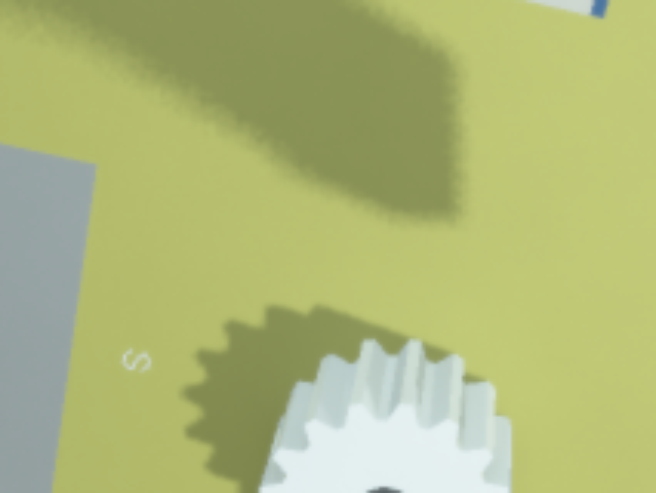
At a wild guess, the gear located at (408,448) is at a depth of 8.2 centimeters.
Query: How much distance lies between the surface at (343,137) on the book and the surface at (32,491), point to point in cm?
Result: 6.6
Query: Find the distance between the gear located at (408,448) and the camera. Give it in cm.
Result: 17.9
